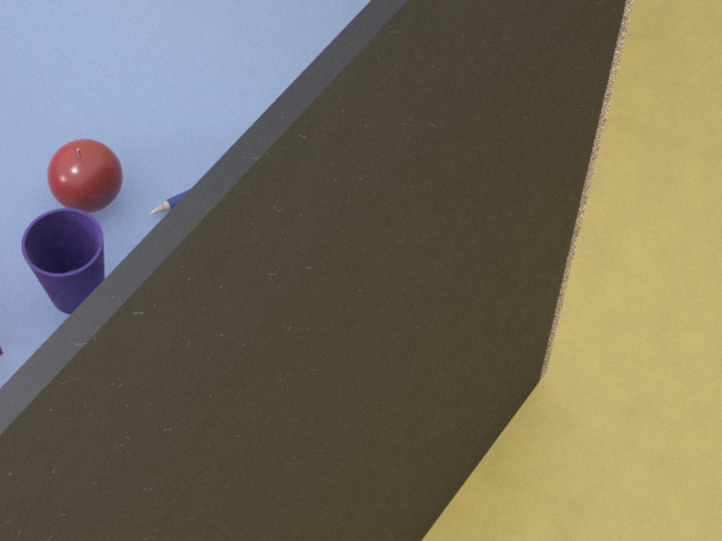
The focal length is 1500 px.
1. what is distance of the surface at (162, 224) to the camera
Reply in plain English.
The distance between the lens and the surface at (162, 224) is 912 mm.
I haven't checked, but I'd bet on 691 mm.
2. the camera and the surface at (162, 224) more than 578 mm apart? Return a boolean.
true
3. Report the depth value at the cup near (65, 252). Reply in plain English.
Relative to the camera, the cup near (65, 252) sits at a depth of 1405 mm.
